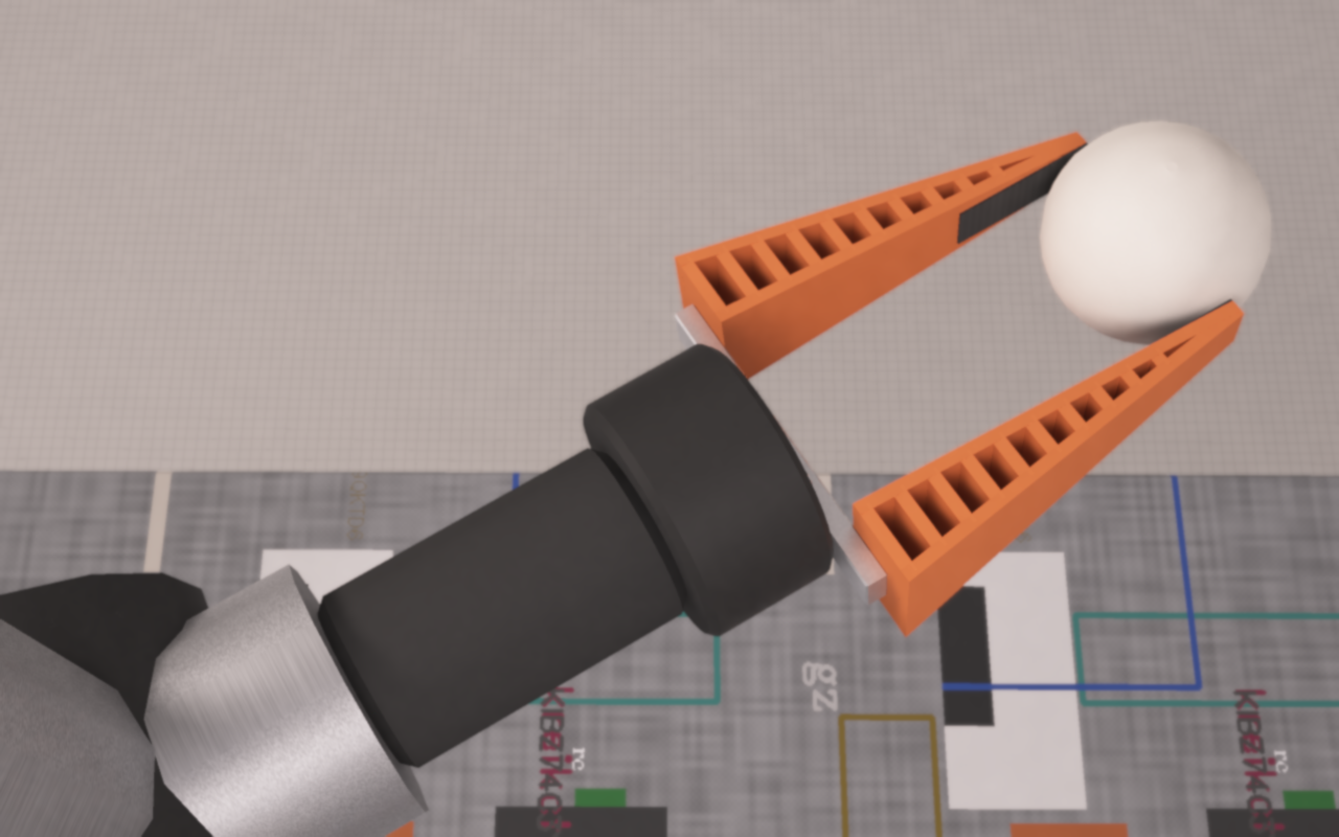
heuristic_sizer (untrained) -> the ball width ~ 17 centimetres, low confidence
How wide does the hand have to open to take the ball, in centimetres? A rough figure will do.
The physical width of the ball comes out to 5 centimetres.
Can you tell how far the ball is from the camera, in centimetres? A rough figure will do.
In camera coordinates, the ball has a depth of 41 centimetres.
